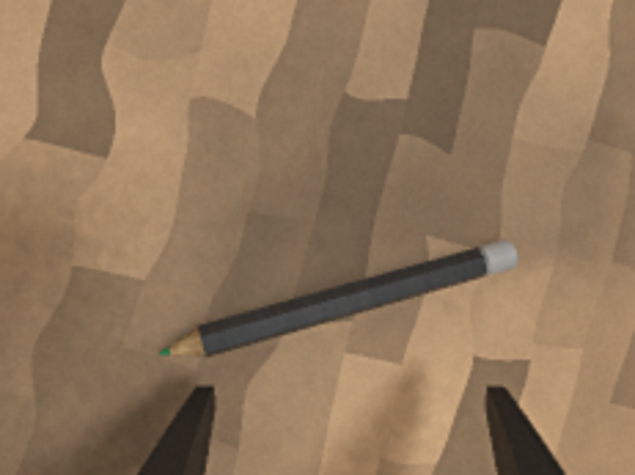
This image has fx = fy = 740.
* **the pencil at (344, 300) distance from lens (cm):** 19.6
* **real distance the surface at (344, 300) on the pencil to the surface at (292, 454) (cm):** 4.6
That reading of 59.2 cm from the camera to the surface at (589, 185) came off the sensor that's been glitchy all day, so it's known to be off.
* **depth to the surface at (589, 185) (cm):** 21.9
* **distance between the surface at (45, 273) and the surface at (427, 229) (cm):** 10.2
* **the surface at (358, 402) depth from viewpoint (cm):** 20.8
